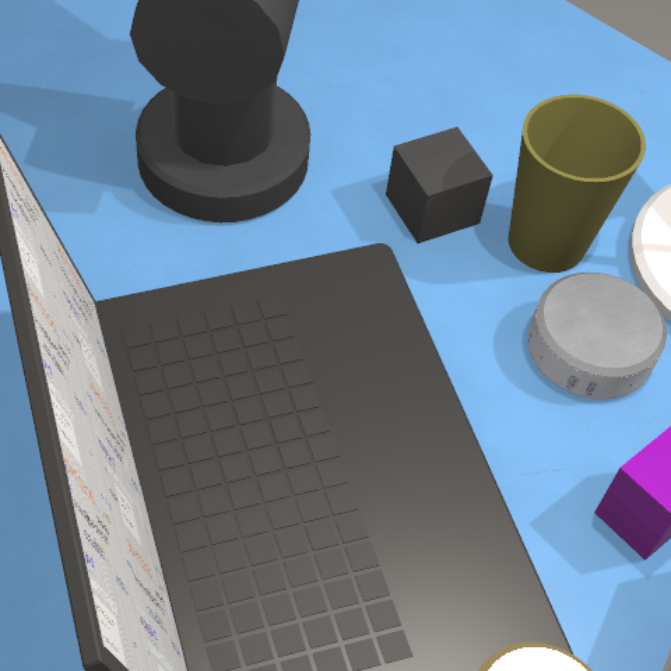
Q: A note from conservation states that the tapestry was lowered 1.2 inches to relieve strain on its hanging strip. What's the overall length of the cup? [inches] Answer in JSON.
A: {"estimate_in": 4.8}
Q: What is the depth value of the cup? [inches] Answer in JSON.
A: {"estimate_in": 30.3}
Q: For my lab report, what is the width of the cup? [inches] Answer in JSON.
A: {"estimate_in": 2.8}
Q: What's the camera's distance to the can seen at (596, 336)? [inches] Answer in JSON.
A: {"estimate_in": 30.1}
